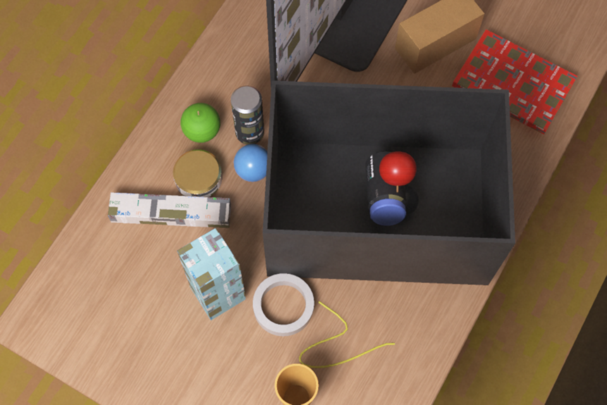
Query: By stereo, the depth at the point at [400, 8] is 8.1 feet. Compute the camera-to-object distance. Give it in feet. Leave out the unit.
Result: 8.1
